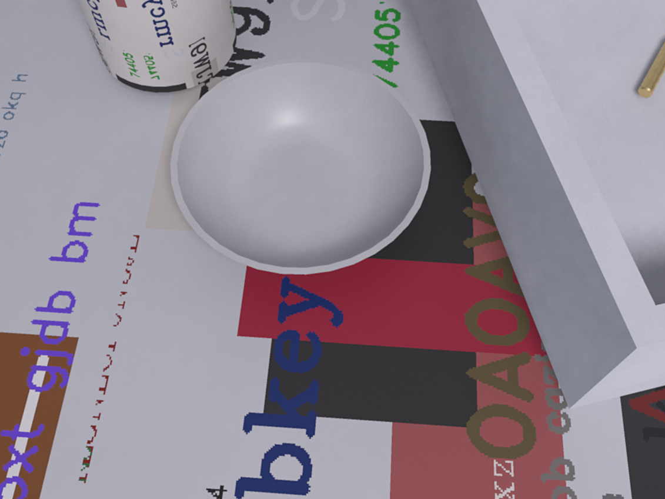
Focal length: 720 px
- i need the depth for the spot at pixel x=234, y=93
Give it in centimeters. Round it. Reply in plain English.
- The scene depth at the spot at pixel x=234, y=93 is 35 cm.
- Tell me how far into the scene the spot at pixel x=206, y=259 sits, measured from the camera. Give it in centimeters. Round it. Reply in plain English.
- The spot at pixel x=206, y=259 is at a depth of 33 cm.
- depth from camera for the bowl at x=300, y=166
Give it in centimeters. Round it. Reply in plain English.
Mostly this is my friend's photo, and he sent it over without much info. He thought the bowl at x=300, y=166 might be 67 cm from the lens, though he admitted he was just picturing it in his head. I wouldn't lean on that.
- The camera is separated from the bowl at x=300, y=166 by 35 cm.
